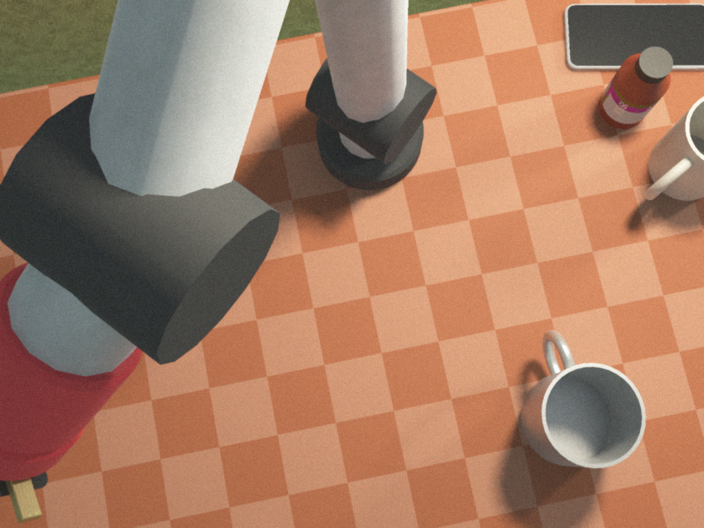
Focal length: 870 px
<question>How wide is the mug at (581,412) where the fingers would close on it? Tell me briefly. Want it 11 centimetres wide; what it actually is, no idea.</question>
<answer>Roughly 10.7 centimetres.</answer>
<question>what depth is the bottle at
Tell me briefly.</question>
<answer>Looks like 79.2 centimetres.</answer>
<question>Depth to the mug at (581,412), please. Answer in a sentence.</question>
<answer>The depth is 80.7 centimetres.</answer>
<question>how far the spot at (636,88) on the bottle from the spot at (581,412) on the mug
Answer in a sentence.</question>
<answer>I get 30.1 centimetres.</answer>
